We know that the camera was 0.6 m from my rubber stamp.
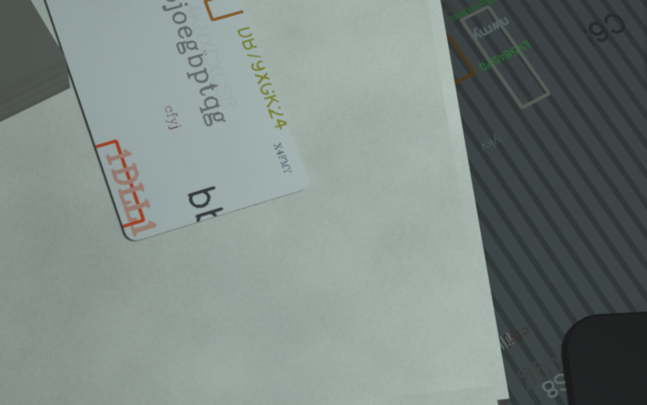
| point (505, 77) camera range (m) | 1.08 |
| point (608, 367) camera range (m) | 1 |
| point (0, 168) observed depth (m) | 0.44 |
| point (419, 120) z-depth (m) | 0.46 |
